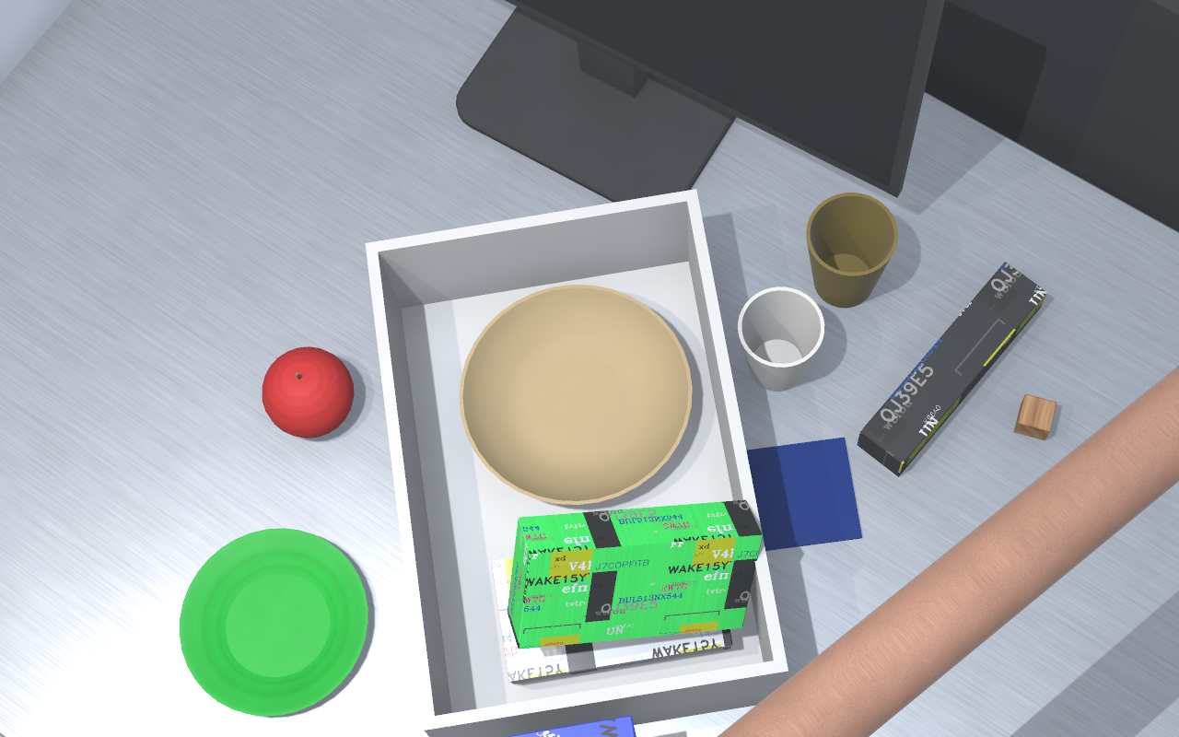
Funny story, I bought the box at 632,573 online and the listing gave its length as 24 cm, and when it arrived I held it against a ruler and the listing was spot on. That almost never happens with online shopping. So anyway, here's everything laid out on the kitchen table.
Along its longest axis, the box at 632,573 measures 24 cm.
